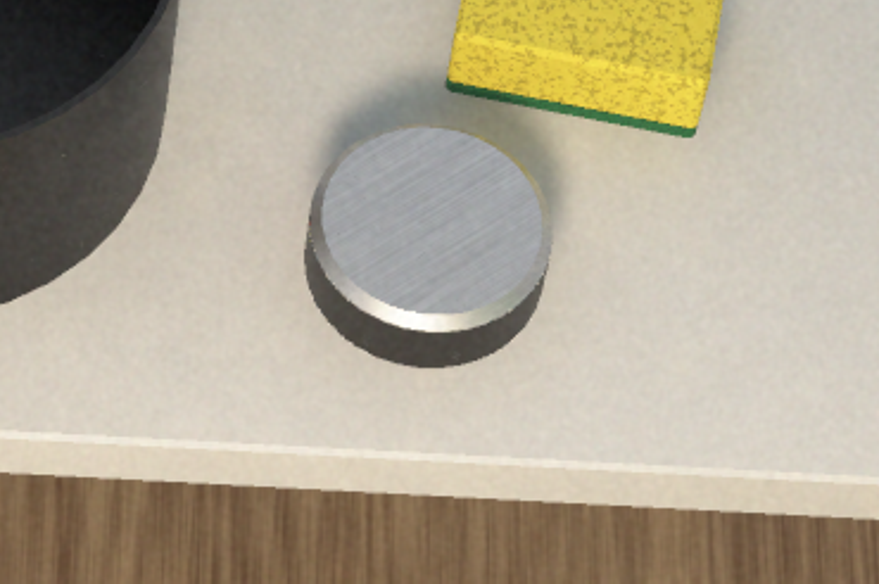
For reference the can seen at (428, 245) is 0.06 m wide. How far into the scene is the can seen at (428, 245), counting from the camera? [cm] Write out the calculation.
Real size = 6.0 cm (your figure)
Opposite edges: (310, 226), (546, 266)
Size in pixels = sqrt((546 - 310)^2 + (266 - 226)^2) = 239 px
Focal length: about 4310 px
Depth = focal length * real size / size in pixels = 4310 * 6.0 / 239 = 108.2 cm
